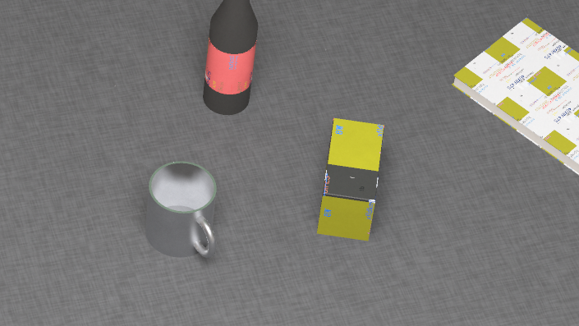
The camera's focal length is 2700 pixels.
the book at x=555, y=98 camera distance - 3.5 meters
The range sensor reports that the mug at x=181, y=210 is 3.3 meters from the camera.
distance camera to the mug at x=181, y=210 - 3.3 meters
